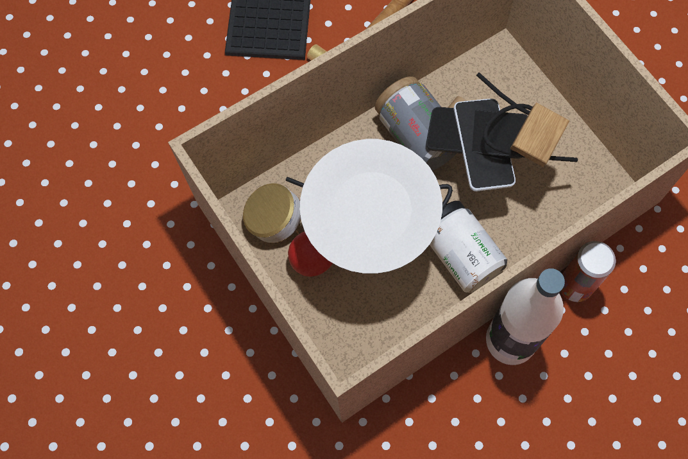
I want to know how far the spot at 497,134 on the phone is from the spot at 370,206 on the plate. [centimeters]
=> approx. 22cm
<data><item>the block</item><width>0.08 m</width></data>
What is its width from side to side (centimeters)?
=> 8cm
